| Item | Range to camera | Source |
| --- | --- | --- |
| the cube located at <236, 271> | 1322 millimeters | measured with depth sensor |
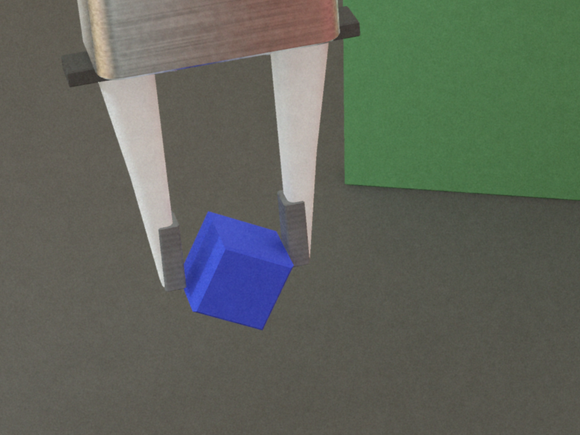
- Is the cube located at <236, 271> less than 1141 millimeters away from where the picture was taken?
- No.
